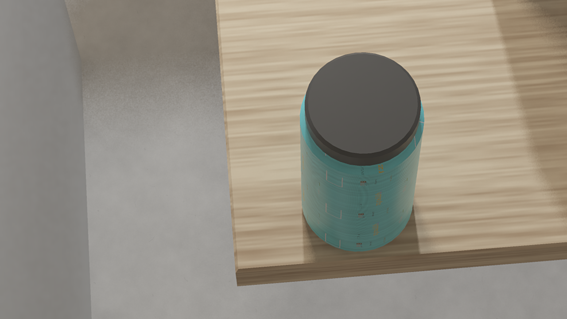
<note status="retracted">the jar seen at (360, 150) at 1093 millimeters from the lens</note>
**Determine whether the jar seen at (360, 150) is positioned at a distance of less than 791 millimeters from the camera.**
No

